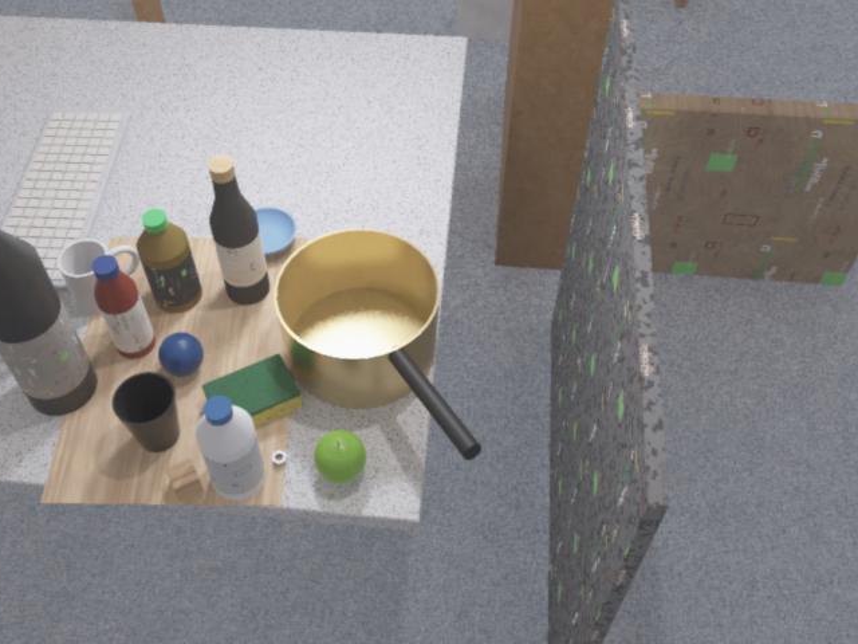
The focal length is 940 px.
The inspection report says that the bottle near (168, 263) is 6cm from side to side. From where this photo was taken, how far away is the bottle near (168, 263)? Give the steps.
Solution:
Actual span: about 6.0 cm, as given
Edge pixels: (144, 268), (191, 252)
Span in pixels = sqrt((191 - 144)^2 + (268 - 252)^2) = 50 px
Depth = focal length * actual span / span in pixels = 940 * 6.0 / 50 = 112.8 cm
